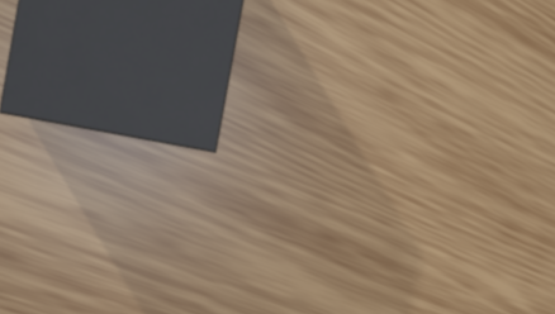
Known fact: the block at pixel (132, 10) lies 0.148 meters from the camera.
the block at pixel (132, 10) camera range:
0.148 meters
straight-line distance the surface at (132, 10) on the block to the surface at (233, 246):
0.079 meters
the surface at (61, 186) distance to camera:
0.188 meters
